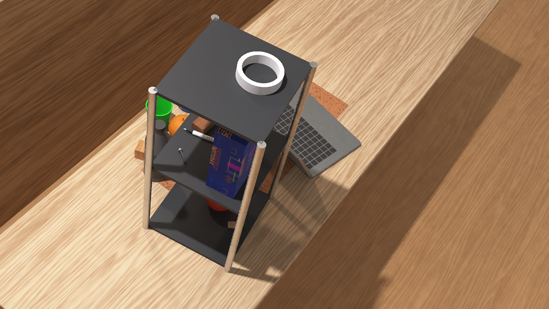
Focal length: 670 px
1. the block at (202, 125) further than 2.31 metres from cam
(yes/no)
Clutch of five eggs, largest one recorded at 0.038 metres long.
no
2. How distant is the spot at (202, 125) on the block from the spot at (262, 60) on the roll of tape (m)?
Close to 0.27 metres.
